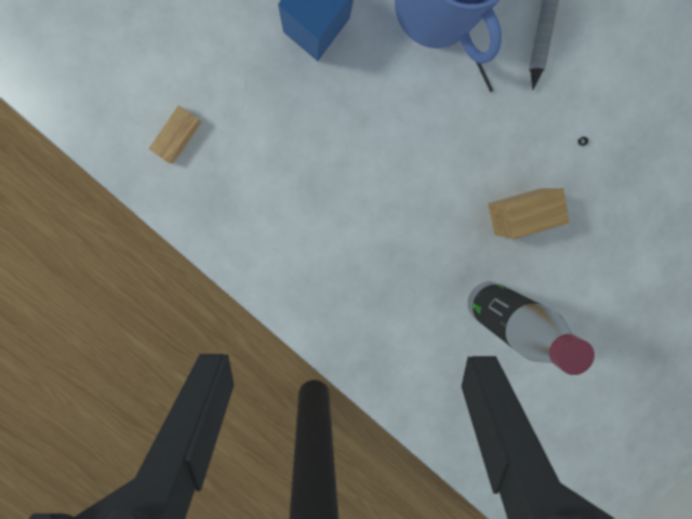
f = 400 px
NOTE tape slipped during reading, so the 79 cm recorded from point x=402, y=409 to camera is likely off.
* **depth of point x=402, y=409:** 49 cm
